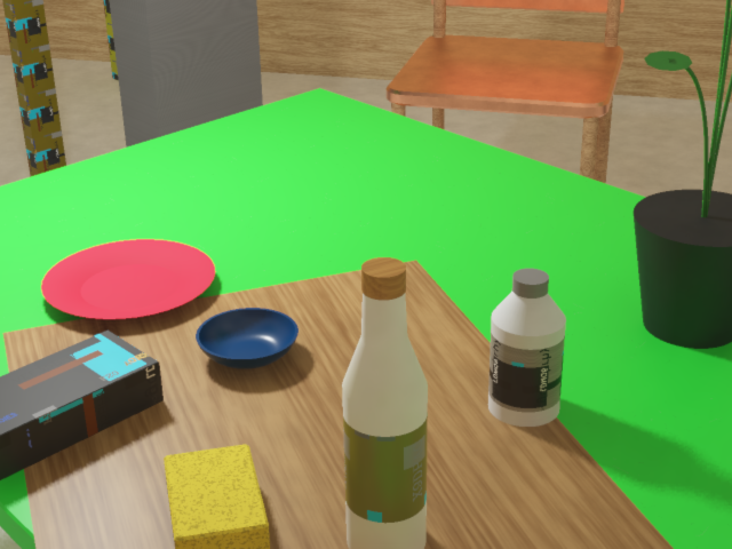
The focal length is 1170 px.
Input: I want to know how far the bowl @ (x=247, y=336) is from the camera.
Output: 115.2 cm
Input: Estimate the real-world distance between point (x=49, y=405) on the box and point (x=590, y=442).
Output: 45.8 cm
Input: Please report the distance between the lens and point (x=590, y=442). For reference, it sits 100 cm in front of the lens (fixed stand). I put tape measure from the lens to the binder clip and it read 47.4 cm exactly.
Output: 100 cm
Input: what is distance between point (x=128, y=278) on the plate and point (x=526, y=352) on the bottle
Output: 48.9 cm
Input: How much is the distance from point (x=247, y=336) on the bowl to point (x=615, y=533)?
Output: 42.2 cm
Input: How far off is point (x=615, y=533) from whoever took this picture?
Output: 89.5 cm
